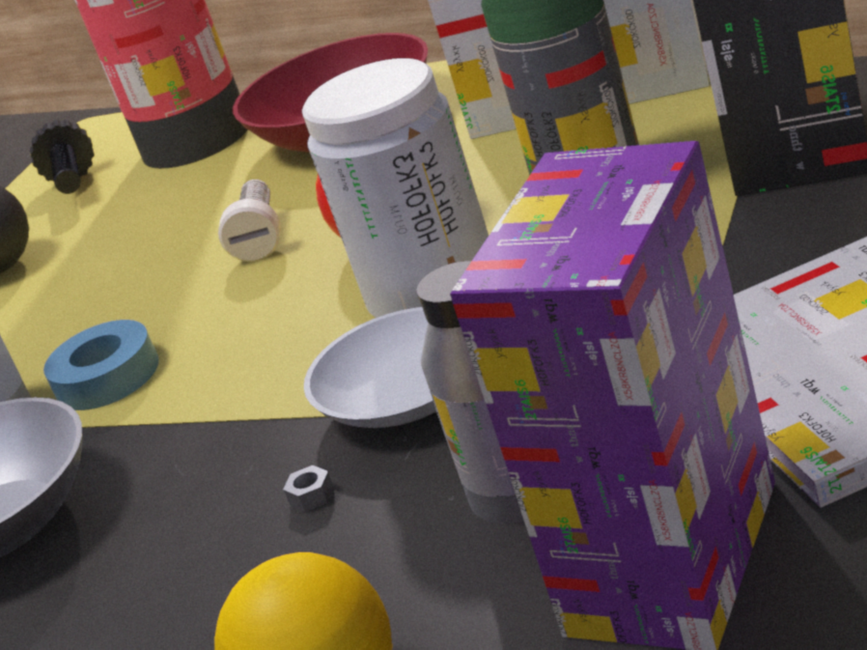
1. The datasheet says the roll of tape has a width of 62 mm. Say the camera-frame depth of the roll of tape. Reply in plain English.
848 mm from the camera.
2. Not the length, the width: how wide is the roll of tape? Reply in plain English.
62 mm wide.
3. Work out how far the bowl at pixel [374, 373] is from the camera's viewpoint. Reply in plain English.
776 mm.
